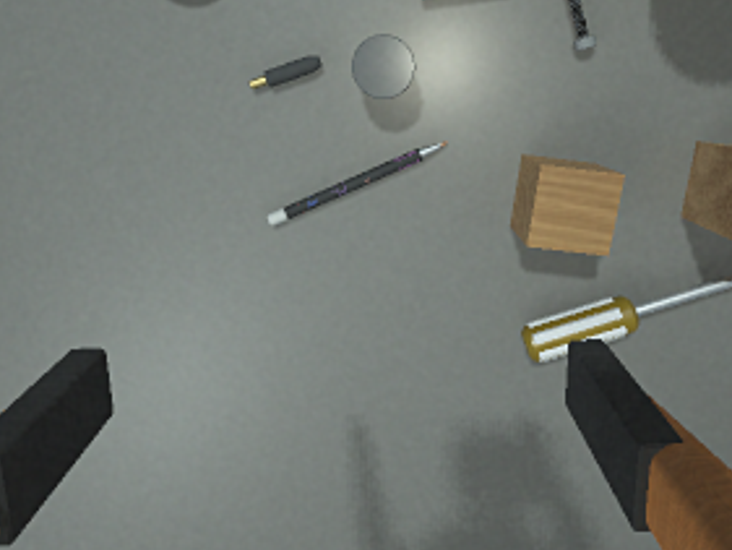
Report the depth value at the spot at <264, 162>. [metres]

0.351

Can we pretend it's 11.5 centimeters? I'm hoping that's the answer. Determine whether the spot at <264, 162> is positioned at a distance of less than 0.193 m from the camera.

nope

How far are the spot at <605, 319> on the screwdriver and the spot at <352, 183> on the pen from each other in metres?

0.172

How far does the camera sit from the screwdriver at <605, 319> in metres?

0.351

